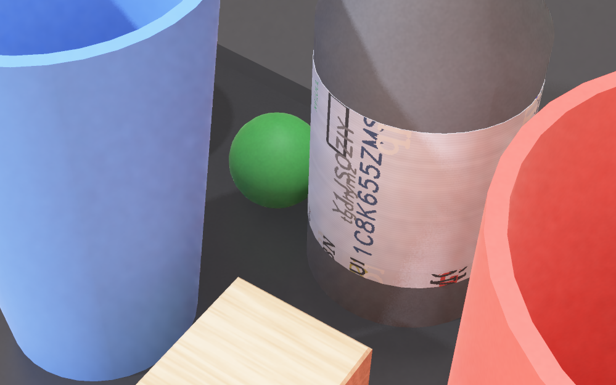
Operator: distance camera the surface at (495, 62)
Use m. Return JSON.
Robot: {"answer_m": 0.193}
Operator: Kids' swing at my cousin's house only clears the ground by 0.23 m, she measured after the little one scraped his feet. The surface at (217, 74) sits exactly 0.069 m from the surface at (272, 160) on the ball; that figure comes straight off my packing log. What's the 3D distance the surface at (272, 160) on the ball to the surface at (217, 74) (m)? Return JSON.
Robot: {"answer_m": 0.069}
